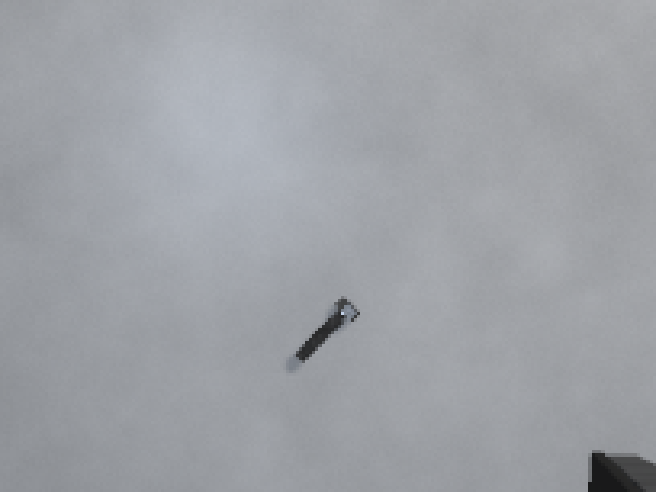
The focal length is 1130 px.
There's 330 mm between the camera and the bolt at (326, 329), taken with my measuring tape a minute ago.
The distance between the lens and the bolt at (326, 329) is 330 mm.
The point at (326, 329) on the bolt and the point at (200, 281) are 39 mm apart.
